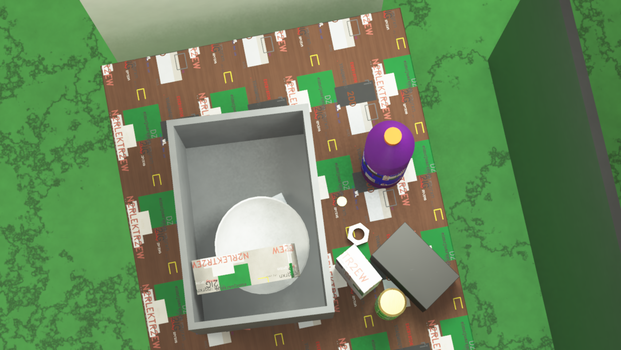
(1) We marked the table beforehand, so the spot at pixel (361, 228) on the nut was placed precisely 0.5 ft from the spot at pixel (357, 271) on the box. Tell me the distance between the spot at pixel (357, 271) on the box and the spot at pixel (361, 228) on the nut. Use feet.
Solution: 0.5 ft
